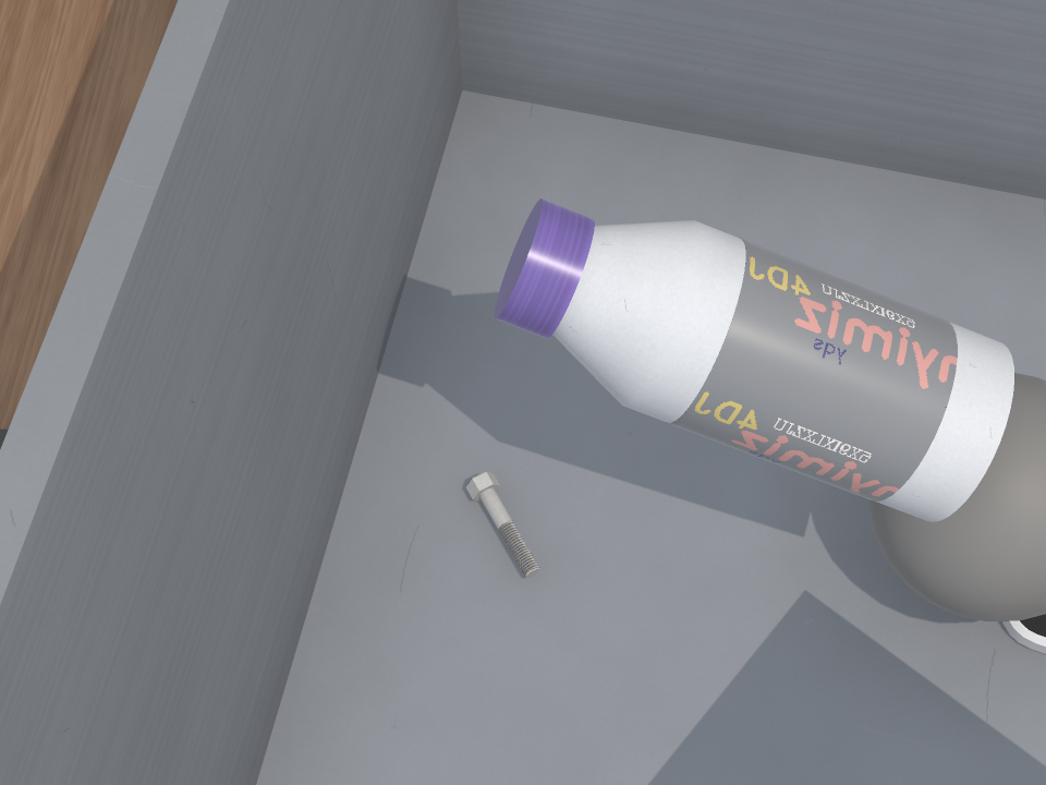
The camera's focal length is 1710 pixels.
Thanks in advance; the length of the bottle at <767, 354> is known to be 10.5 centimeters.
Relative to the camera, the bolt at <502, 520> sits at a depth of 42.3 centimeters.
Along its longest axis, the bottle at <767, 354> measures 10.5 centimeters.
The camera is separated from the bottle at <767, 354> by 33.5 centimeters.
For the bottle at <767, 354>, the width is 4 centimeters.
